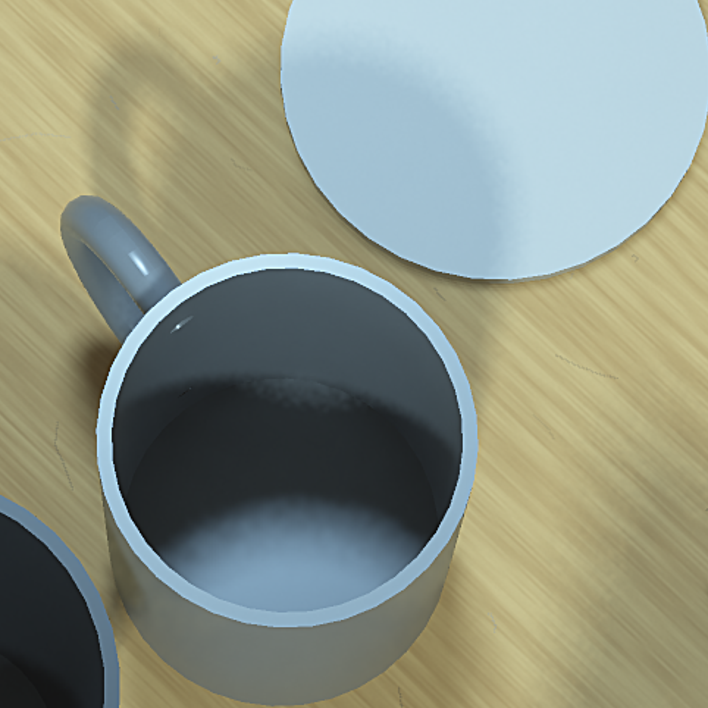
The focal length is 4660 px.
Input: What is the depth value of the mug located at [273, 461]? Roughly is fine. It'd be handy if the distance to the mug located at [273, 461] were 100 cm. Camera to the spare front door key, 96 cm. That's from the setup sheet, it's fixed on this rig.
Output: 103 cm
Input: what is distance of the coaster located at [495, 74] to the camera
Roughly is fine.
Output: 105 cm
